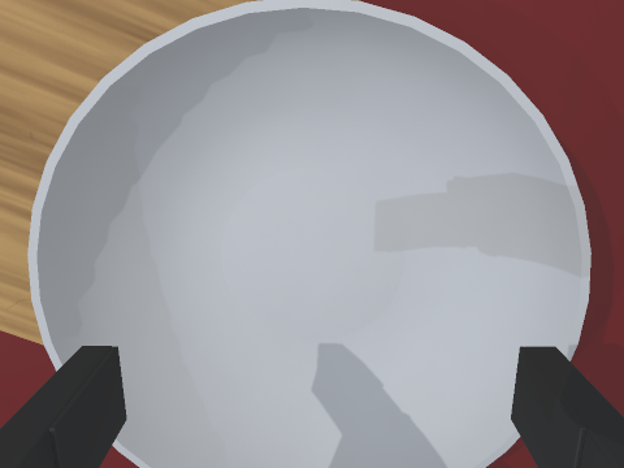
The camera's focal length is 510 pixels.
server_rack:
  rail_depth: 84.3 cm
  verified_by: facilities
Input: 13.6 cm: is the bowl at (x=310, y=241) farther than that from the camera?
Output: Yes.
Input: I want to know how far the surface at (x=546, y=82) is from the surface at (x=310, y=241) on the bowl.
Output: About 11.1 cm.
